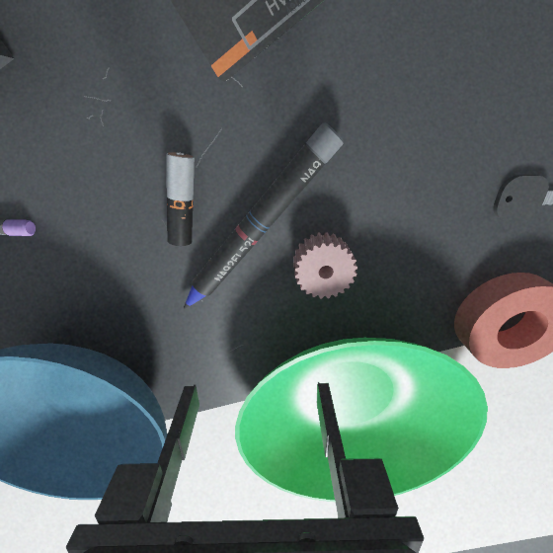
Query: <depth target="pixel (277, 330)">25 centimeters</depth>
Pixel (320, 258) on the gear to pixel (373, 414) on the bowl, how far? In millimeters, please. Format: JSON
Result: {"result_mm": 192}
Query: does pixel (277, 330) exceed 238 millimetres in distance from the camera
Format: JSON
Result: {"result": true}
